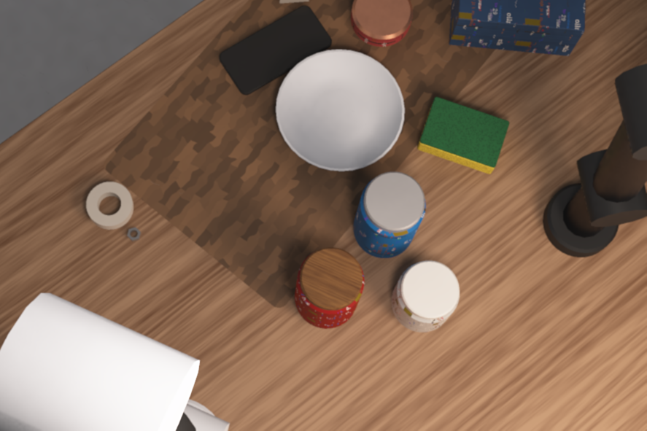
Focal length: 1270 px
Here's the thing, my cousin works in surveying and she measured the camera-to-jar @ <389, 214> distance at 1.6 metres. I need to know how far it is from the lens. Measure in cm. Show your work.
Depth = 160.0 cm (given)
So the depth is 160.0 cm.
